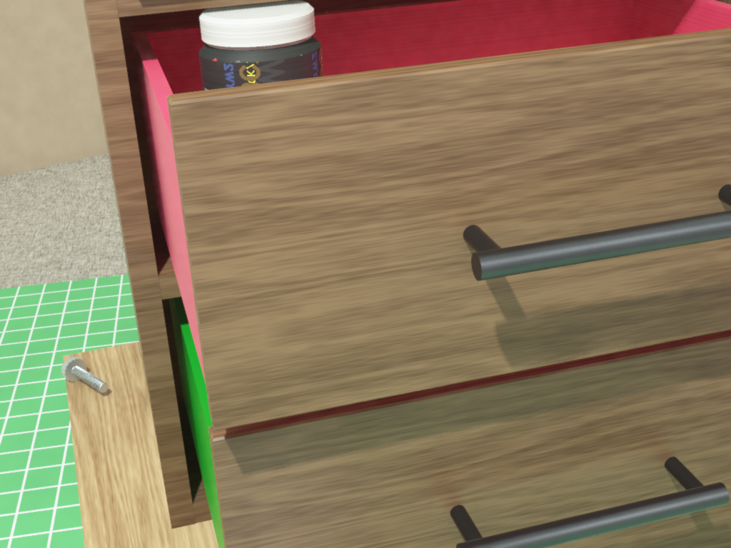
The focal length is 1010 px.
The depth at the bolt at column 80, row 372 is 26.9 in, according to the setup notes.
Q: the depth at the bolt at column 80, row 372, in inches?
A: 26.9 in
